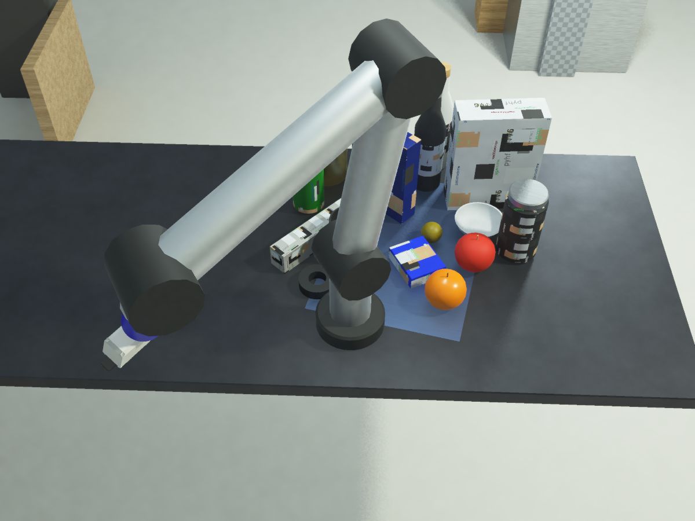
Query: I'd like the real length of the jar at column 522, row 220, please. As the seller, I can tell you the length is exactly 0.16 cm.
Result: Roughly 0.16m. The 0.16 cm figure must have the wrong number or unit.
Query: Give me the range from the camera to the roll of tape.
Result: 1.4m
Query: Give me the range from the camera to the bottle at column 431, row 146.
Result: 1.52m
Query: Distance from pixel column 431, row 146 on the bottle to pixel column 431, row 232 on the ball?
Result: 0.17m
